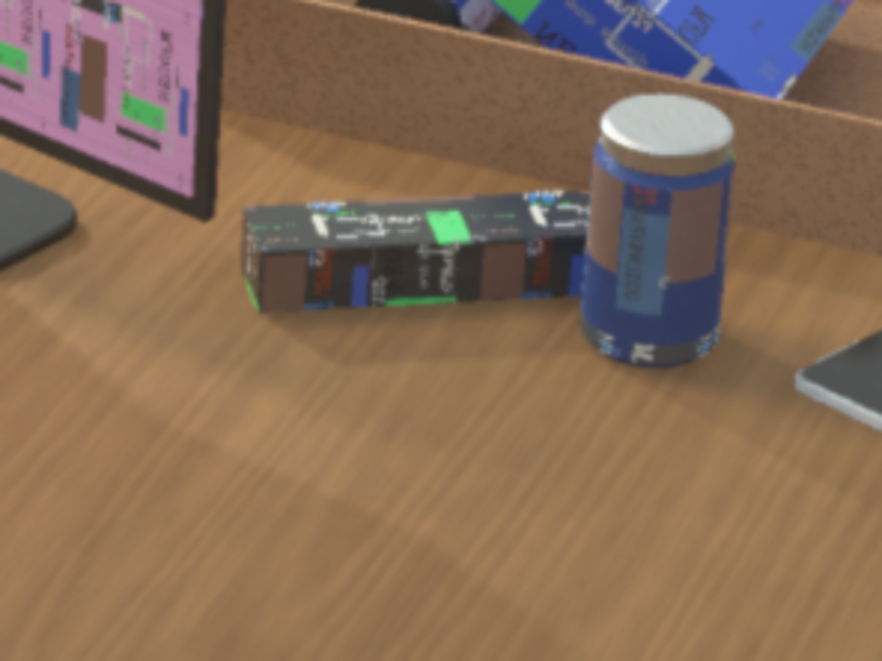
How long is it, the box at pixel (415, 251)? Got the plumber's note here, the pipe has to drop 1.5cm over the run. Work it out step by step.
Depth ≈ 297.7 cm
Endpoints: (239, 259), (584, 243)
Span in pixels = √((584 - 239)² + (259 - 243)²) = 345 px
Focal length ≈ 5880 px
Real span = depth · span in pixels / focal length = 297.7 · 345 / 5880 = 17.5 cm
